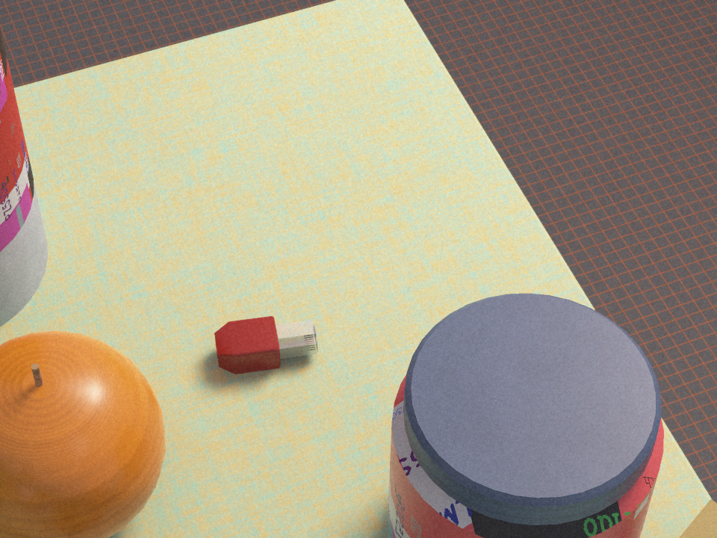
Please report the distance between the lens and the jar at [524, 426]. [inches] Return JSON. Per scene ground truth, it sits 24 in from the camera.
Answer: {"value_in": 24}
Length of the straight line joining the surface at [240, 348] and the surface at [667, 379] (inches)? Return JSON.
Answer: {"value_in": 54.7}
